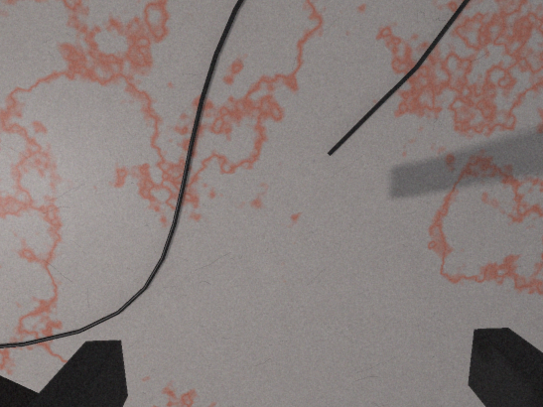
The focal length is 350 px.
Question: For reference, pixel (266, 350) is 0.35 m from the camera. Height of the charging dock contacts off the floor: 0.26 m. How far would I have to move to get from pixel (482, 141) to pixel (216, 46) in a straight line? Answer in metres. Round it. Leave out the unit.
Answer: 0.24

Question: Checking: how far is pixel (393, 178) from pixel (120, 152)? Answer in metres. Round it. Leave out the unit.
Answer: 0.24

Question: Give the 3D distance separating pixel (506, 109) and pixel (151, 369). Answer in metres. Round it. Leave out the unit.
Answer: 0.41

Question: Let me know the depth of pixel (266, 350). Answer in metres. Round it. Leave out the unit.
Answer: 0.35

